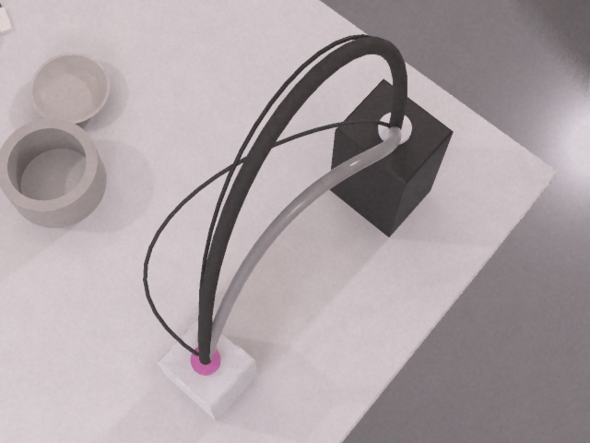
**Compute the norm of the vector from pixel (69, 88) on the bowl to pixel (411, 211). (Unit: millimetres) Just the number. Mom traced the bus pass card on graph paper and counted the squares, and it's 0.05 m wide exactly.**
379

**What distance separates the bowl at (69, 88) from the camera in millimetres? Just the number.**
983

